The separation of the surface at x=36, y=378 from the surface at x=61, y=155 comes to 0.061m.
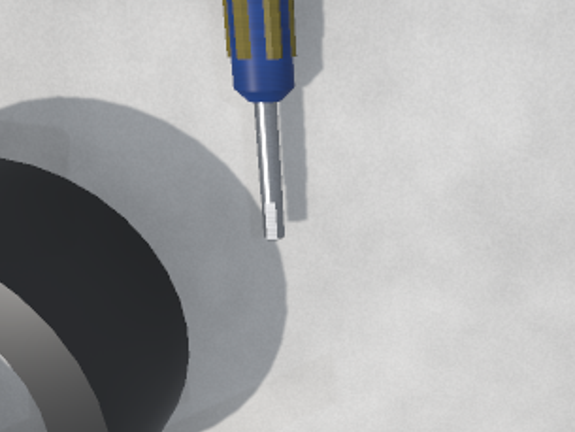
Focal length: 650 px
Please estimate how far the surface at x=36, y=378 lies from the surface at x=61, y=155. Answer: 0.061m.
